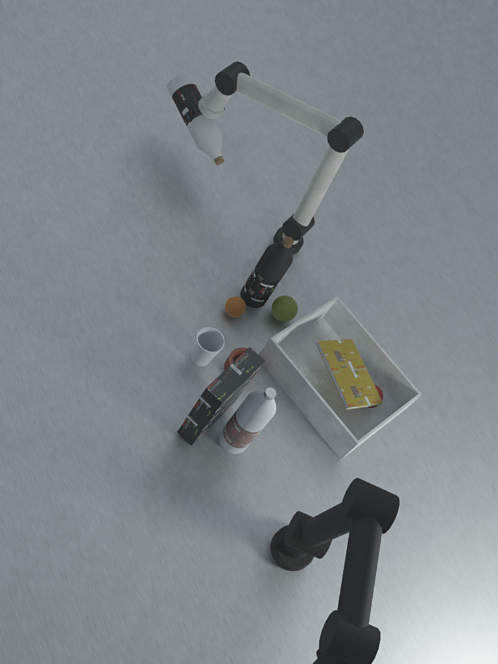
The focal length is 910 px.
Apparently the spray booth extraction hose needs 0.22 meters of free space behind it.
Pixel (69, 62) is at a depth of 3.12 meters.
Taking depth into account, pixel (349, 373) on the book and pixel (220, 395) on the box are 0.54 meters apart.
